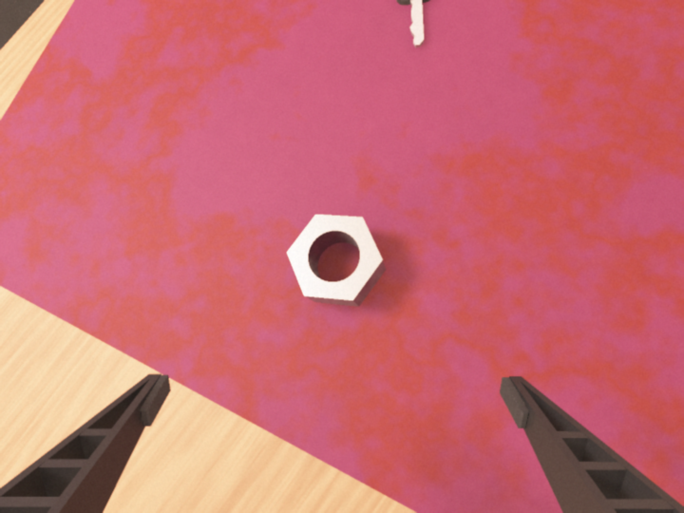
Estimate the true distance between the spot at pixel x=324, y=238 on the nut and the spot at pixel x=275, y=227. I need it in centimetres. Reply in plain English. I get 3.4 cm.
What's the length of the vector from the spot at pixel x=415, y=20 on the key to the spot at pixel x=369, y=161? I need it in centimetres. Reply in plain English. They're about 8.5 cm apart.
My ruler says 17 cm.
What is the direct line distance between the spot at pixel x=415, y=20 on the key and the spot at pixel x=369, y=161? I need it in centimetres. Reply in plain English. It's 17 cm.
